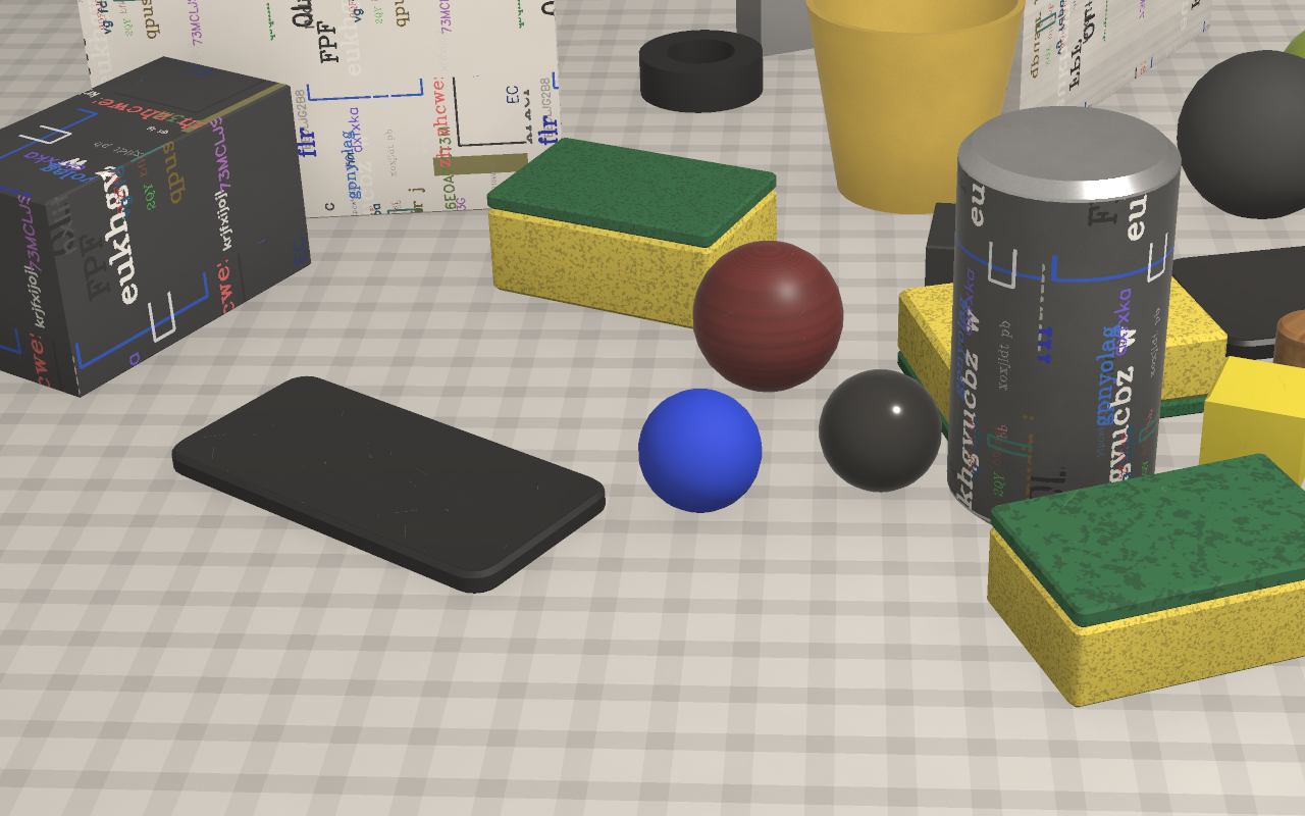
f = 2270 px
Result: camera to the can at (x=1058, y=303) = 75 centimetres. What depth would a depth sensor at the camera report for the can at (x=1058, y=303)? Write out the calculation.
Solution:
Depth: about 75.0 cm (from the question)
There's nothing to calculate: the depth is 75.0 cm.
